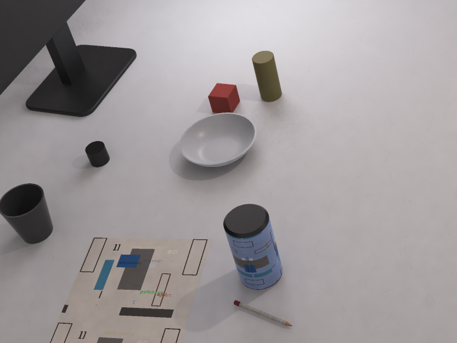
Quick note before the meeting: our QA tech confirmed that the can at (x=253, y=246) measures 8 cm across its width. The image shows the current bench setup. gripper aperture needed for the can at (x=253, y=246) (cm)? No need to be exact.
8 cm
